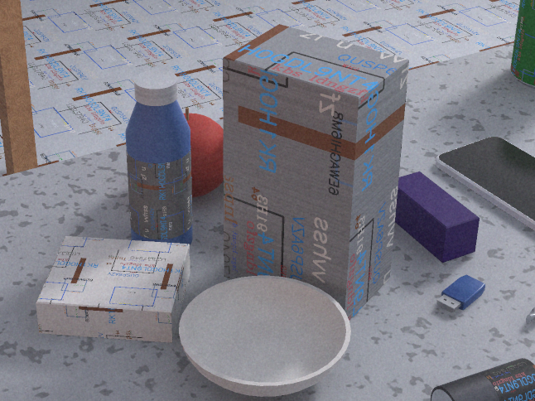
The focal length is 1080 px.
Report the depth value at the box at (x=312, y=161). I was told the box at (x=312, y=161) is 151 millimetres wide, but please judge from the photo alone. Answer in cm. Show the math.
True span ~ 11.7 cm
Edges: (223, 164), (397, 179)
Span in pixels = sqrt((397 - 223)**2 + (179 - 164)**2) = 175 px
Distance from the camera = focal length * true span / span in pixels = 1080 * 11.7 / 175 = 72.2 cm
